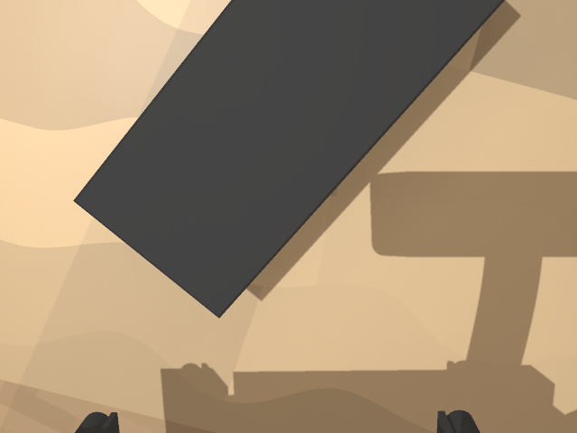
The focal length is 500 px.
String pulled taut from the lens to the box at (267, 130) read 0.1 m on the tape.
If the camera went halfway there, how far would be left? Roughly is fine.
0.05 m.

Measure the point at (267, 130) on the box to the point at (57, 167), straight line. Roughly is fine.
0.06 m.

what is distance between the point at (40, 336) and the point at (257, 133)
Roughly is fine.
0.09 m.

